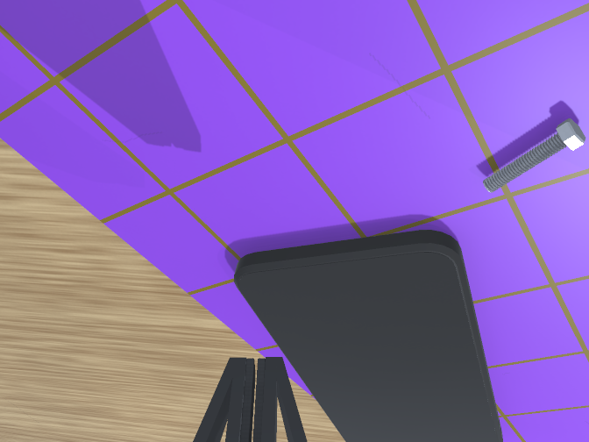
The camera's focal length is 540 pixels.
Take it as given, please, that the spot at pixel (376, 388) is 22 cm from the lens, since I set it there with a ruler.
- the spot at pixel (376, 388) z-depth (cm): 22
